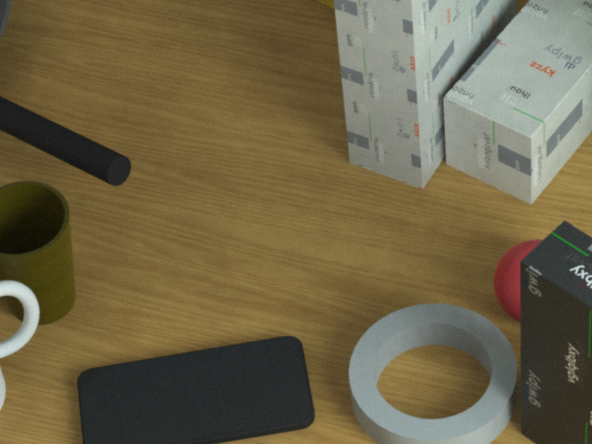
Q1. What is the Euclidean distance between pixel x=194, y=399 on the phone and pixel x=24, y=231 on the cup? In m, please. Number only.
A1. 0.17

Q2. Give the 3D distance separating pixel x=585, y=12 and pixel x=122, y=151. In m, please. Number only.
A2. 0.35

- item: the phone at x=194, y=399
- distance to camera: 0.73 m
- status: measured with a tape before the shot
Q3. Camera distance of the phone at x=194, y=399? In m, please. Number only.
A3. 0.73

